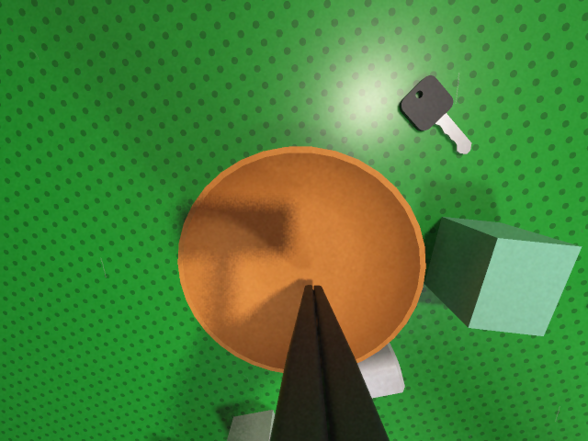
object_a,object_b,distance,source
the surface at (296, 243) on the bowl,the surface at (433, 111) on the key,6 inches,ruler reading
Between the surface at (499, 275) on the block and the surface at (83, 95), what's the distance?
13.5 inches
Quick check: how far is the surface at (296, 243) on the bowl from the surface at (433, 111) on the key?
6 inches
